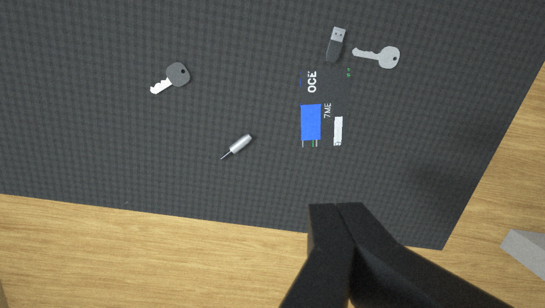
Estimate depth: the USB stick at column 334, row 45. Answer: 228 millimetres
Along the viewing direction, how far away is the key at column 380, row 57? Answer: 238 millimetres
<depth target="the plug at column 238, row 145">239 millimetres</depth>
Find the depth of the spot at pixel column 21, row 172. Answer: 253 millimetres
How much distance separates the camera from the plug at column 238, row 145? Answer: 239 millimetres
